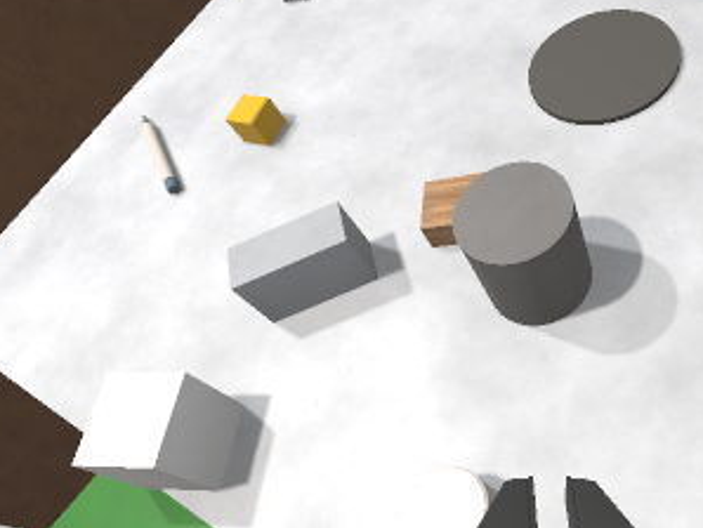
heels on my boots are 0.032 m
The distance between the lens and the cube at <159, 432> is 0.327 m.
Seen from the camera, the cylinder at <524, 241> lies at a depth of 0.274 m.
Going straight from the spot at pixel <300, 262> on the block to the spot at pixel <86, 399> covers 0.169 m.
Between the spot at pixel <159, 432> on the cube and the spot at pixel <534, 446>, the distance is 0.175 m.
